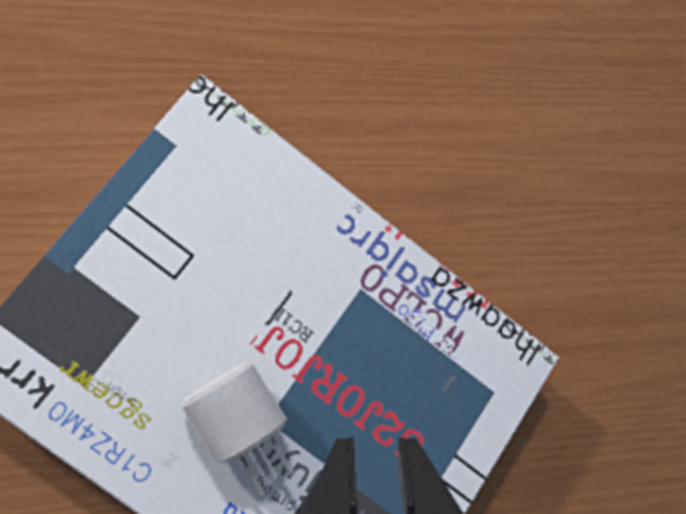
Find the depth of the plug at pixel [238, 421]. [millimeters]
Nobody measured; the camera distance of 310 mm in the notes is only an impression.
Looks like 254 millimetres.
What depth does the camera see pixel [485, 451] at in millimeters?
Maybe 314 millimetres.
